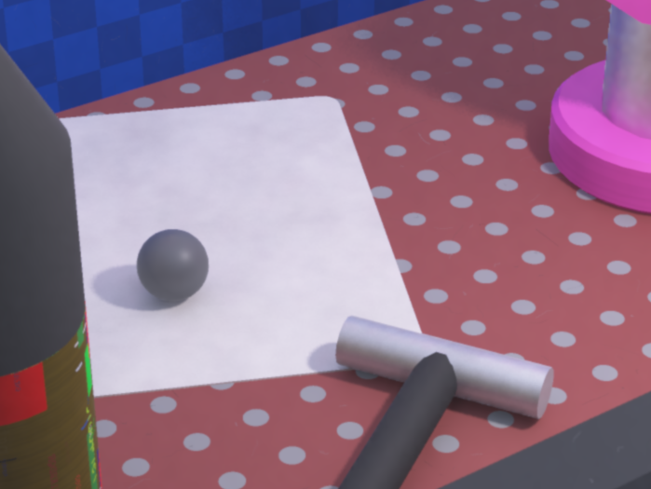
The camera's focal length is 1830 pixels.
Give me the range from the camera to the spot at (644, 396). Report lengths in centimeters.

Somewhere near 40.2 cm.

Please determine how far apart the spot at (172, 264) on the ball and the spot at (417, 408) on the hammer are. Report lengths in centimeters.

Estimated: 17 cm.

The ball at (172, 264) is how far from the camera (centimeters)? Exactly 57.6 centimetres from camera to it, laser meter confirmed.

Depth: 57.6 cm.

